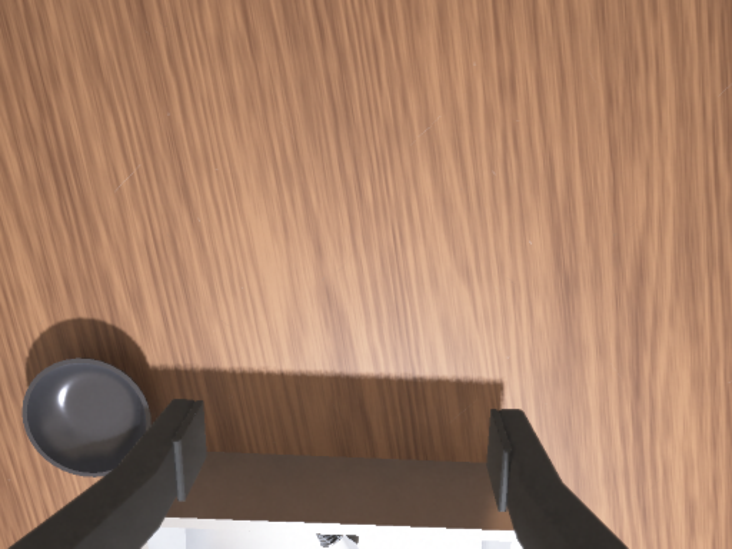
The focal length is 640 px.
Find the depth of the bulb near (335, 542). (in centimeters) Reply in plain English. The bulb near (335, 542) sits about 42.3 cm away.
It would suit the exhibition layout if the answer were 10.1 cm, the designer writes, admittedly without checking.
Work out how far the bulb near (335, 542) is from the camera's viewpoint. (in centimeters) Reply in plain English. Estimated at 42.3 cm.
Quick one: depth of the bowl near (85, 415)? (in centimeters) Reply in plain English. About 42.5 cm.
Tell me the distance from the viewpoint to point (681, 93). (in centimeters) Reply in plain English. It's about 38.1 cm away.
